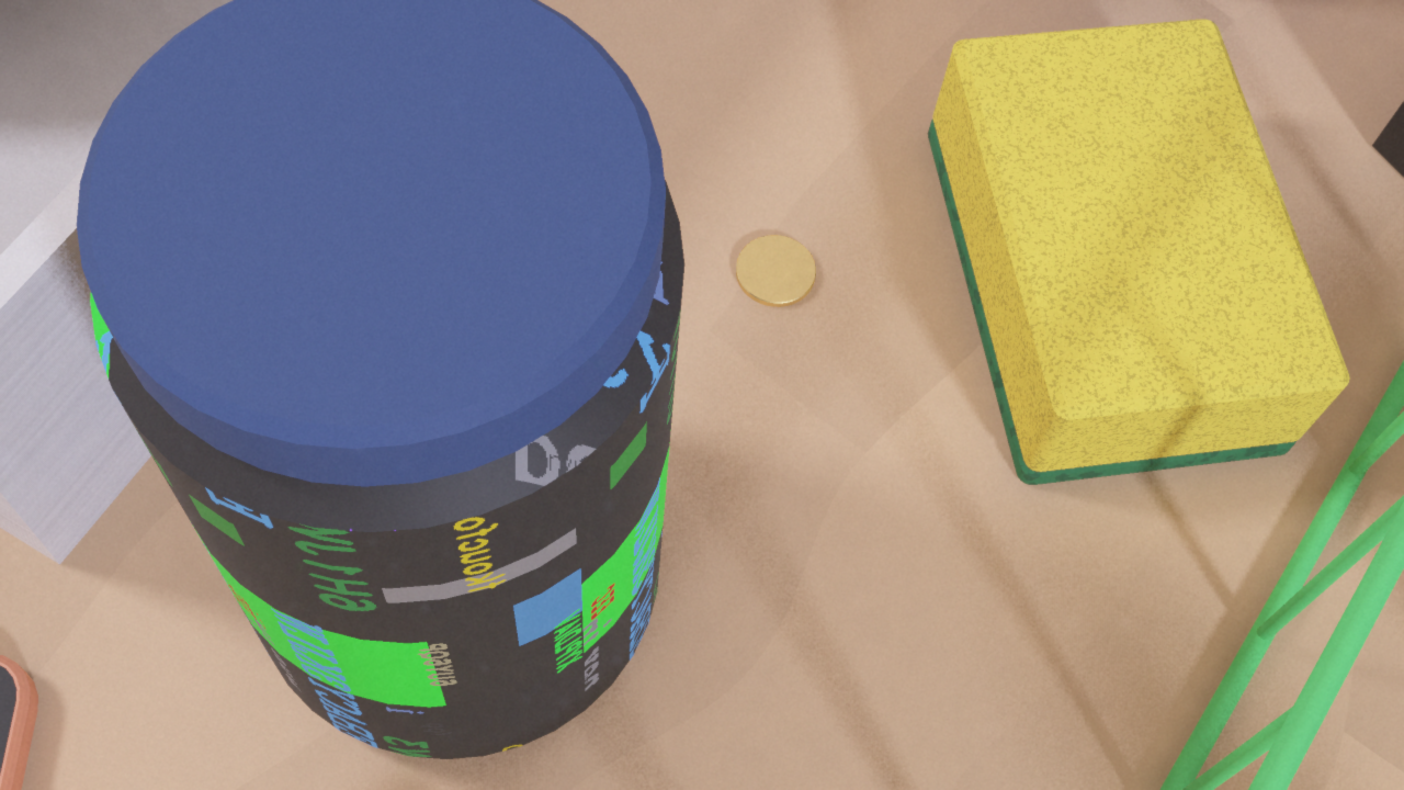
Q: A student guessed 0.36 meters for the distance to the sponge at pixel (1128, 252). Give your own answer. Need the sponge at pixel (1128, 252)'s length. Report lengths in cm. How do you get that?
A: Distance from the camera ≈ 35.1 cm
Opposite edges: (1079, 30), (1193, 465)
Apparent size = sqrt((1193 - 1079)^2 + (465 - 30)^2) = 450 px
Focal length ≈ 1600 px
True size = distance from the camera * apparent size / focal length = 35.1 * 450 / 1600 = 9.9 cm
